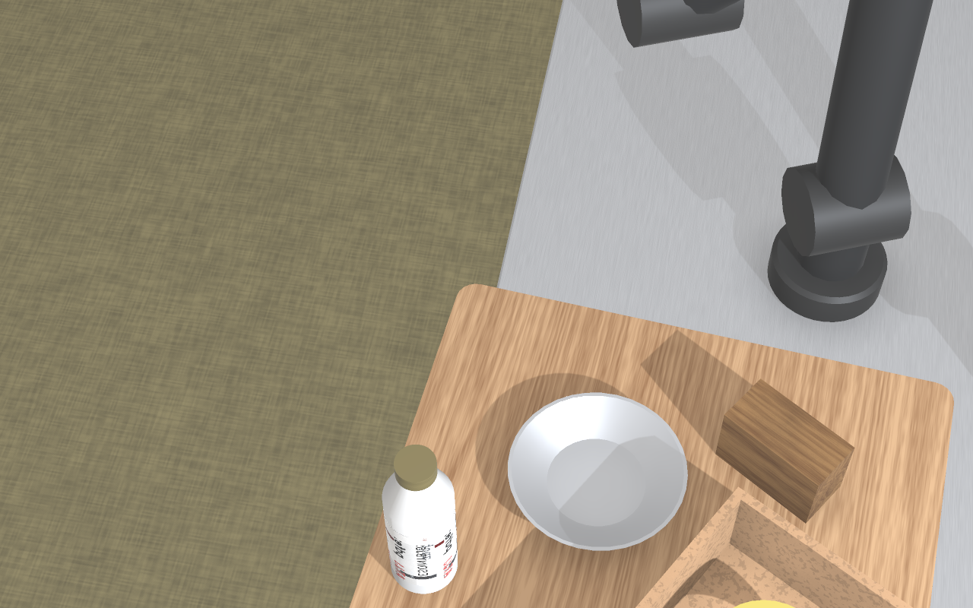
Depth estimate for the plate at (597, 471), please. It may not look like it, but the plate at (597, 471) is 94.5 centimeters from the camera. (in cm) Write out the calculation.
Distance = 94.5 cm (from the question)
There's nothing to calculate: the depth is 94.5 cm.
